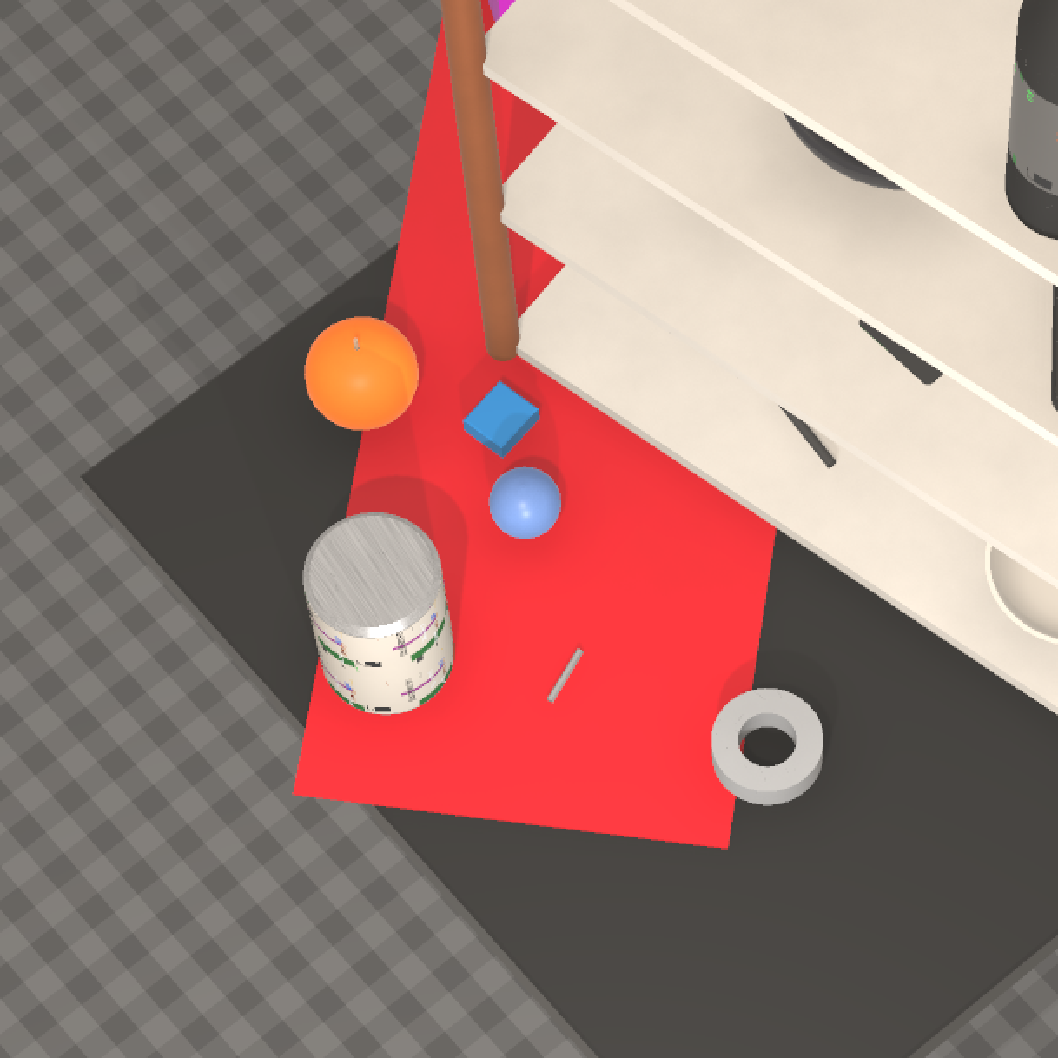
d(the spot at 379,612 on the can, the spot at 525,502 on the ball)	0.14m.
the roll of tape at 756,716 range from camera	2.49m.
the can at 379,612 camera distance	2.42m.
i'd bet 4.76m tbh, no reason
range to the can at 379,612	2.42m.
